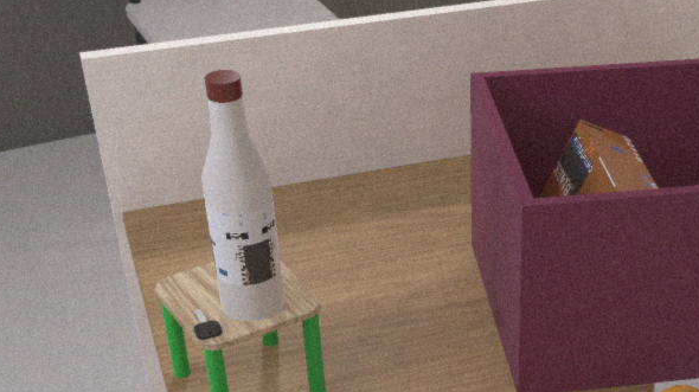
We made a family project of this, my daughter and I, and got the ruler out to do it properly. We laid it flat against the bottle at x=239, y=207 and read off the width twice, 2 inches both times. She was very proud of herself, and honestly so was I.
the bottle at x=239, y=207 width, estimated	2 inches
